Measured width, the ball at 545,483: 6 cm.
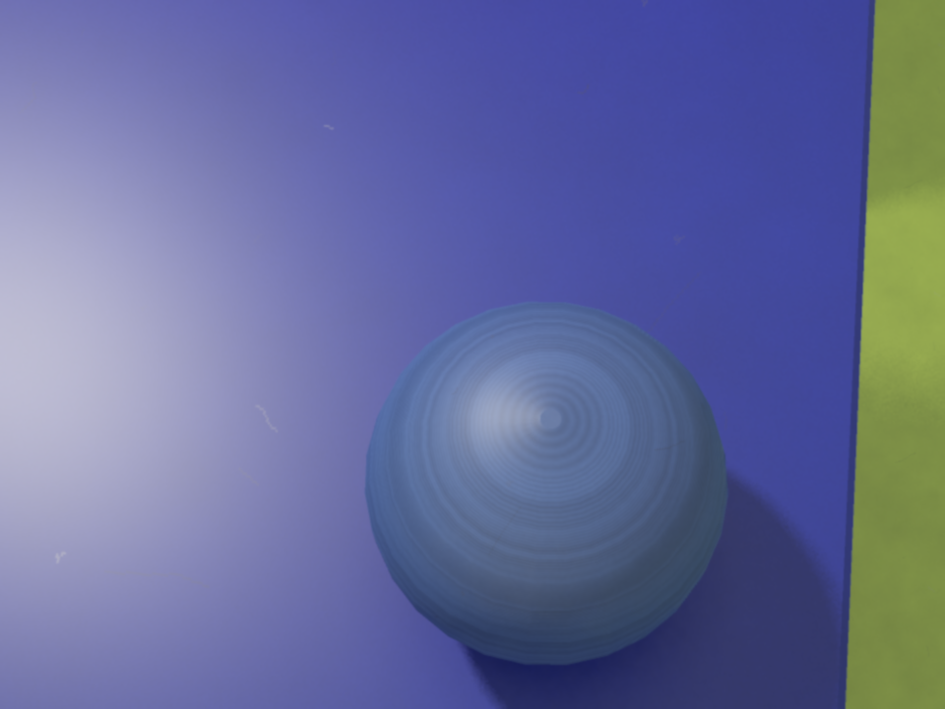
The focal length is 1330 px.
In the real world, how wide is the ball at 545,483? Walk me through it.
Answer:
True size: about 6.0 cm, as given
No estimate is needed, so the answer is 6.0 cm.
